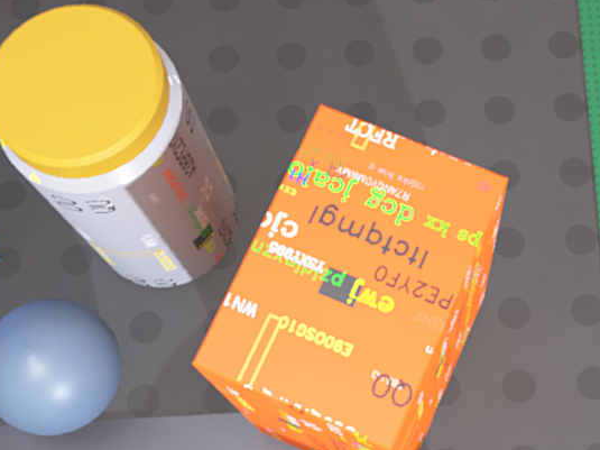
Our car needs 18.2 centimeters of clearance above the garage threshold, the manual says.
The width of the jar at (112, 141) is 6.4 centimeters.
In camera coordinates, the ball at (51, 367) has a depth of 44.1 centimeters.
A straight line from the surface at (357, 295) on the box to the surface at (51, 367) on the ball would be 16.1 centimeters long.
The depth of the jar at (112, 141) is 37 centimeters.
